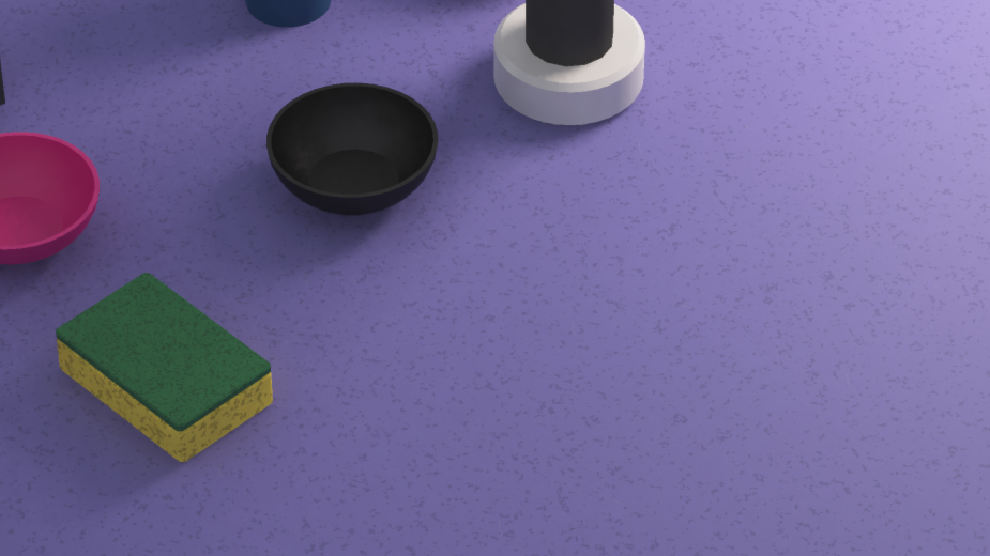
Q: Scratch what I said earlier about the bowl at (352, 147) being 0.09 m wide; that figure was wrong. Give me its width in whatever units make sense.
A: Roughly 0.1 m
